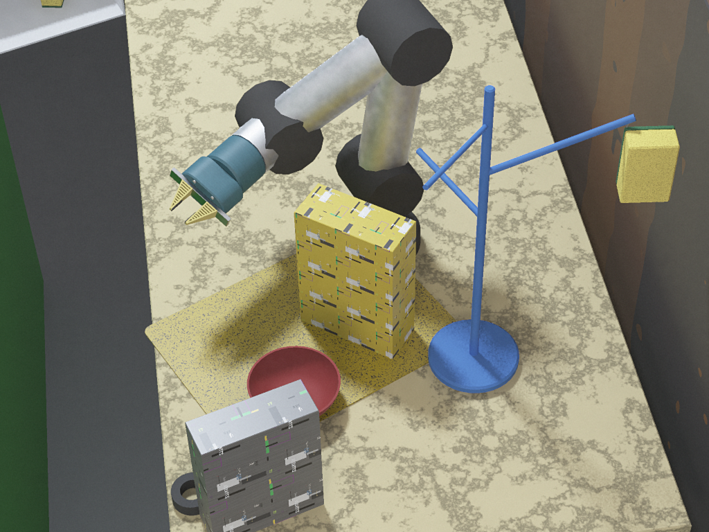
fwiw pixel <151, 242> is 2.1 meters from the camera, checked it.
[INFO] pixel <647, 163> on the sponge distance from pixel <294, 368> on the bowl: 0.53 meters
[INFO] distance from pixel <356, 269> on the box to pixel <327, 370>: 0.14 meters
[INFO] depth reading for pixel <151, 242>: 2.1 meters
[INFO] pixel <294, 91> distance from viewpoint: 1.91 meters
